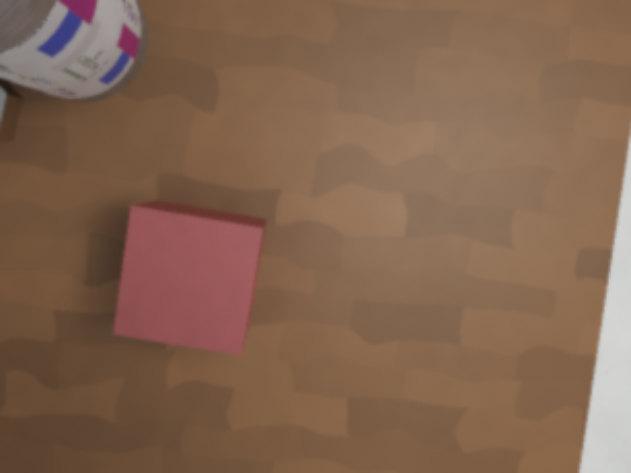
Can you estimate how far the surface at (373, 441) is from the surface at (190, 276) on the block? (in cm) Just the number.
12.4
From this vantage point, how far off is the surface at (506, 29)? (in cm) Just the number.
28.2
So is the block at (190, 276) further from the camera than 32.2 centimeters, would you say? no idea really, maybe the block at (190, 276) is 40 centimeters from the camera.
no
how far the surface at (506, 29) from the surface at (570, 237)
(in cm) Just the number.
9.5
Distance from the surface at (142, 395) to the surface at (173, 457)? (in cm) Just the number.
3.3
